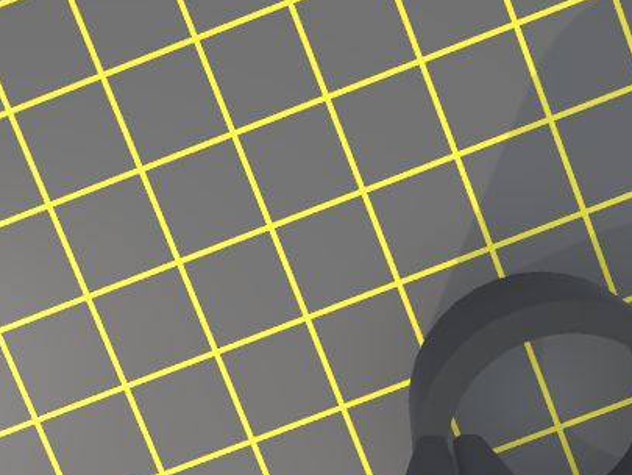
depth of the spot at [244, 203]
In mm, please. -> Roughly 282 mm from the viewpoint.
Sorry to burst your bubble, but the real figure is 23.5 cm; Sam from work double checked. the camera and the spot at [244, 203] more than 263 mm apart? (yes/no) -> No
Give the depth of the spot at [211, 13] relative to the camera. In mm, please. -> 228 mm.
